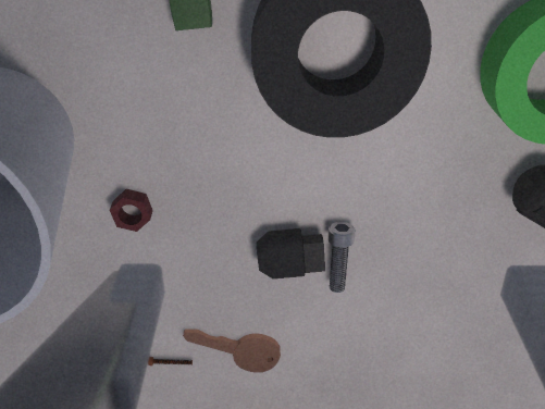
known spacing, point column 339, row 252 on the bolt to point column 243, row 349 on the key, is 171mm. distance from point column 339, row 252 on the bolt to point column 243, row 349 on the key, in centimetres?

17.1

